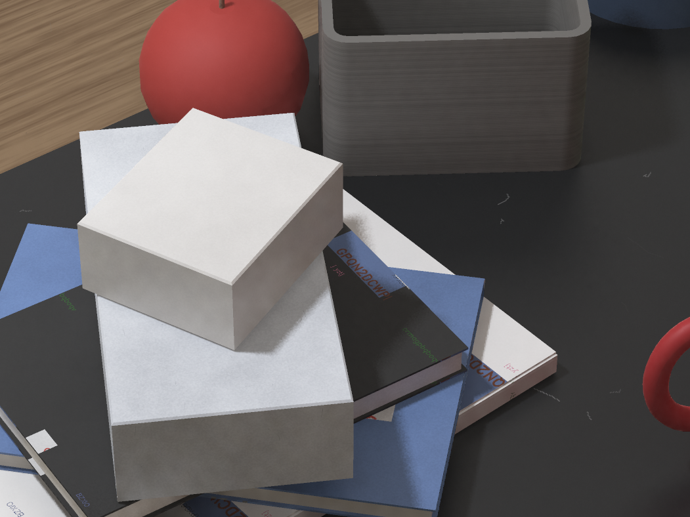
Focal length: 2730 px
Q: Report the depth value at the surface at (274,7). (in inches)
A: About 47.1 inches.
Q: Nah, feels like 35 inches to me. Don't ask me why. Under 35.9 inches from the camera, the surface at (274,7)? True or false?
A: False.
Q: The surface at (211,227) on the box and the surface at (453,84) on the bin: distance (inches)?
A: About 7.8 inches.
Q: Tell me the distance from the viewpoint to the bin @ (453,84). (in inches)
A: About 46.3 inches.
